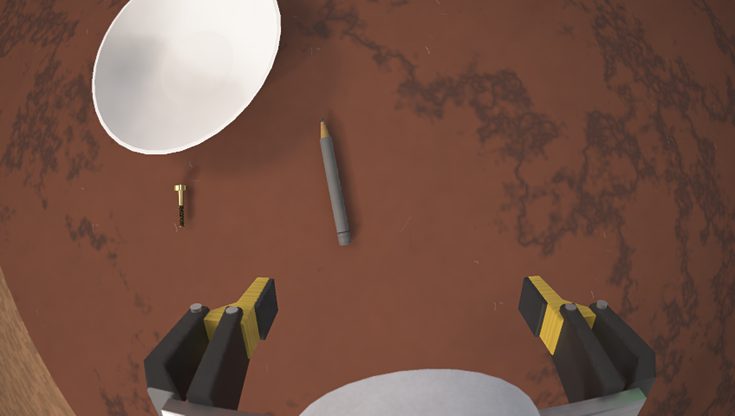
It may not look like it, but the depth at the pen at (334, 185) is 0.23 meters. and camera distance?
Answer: According to the information above, 0.23 meters.
